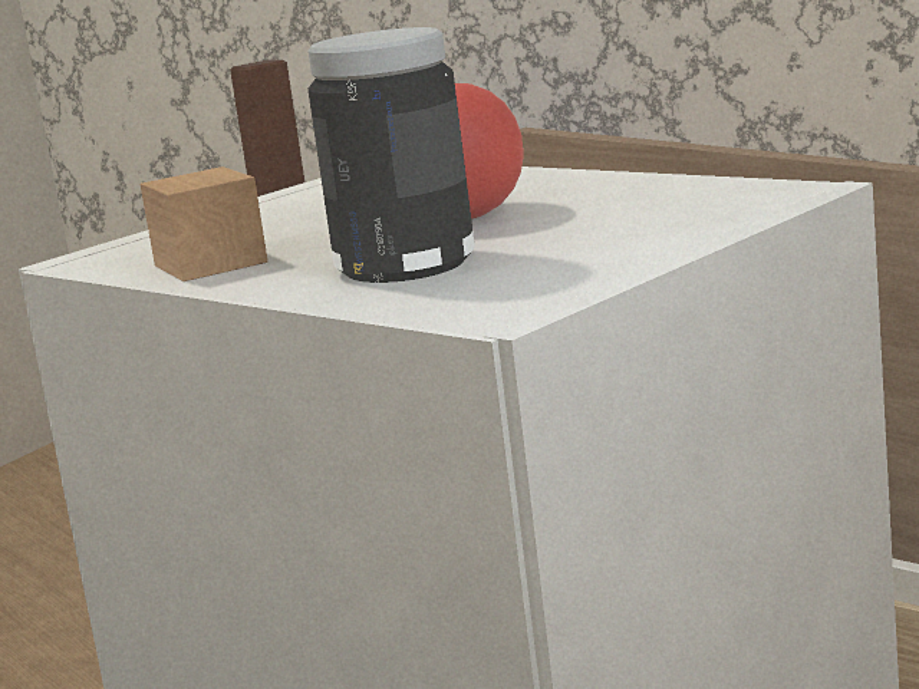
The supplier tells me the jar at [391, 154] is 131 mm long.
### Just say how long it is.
131 mm end to end.

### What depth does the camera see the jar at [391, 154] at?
Depth: 862 mm.

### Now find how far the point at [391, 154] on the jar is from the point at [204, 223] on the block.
Straight line: 141 mm.

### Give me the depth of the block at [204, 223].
The depth is 947 mm.

